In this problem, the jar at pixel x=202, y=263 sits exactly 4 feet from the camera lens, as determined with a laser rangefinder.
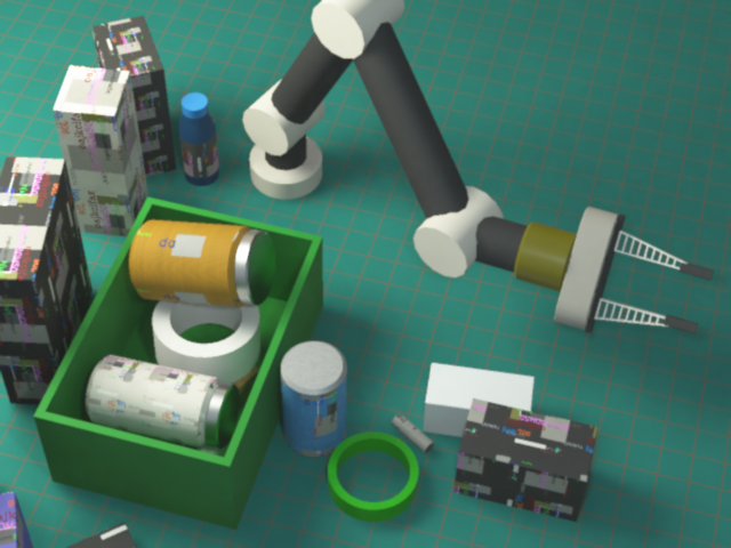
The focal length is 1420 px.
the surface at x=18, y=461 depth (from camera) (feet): 4.1
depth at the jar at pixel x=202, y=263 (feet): 4
